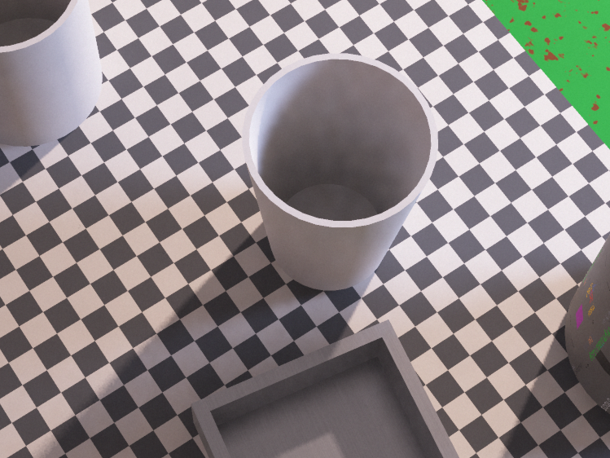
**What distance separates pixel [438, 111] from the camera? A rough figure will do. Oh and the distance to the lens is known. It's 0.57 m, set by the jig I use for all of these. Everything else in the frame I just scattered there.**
0.57 m

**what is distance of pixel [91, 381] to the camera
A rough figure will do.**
approximately 0.52 m

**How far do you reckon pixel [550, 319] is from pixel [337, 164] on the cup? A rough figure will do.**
approximately 0.1 m

